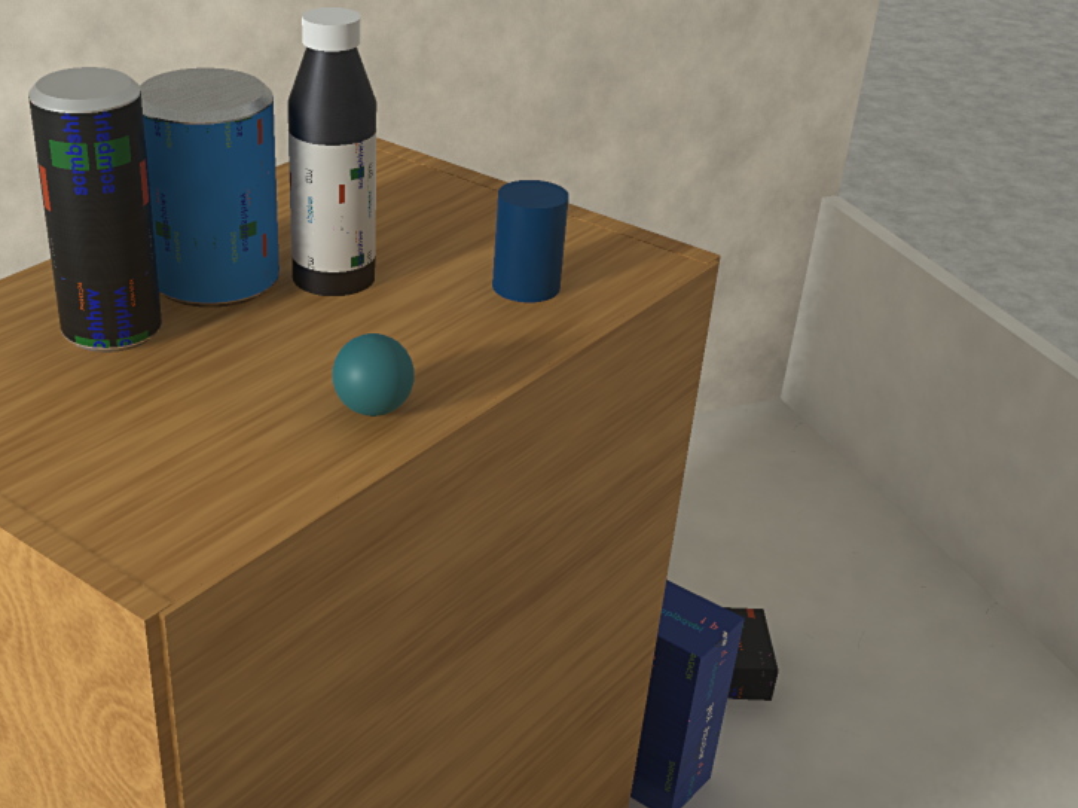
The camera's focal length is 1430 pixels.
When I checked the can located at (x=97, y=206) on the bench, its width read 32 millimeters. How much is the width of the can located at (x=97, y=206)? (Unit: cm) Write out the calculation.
True size = 3.2 cm, as given
No estimate is needed, so the answer is 3.2 cm.
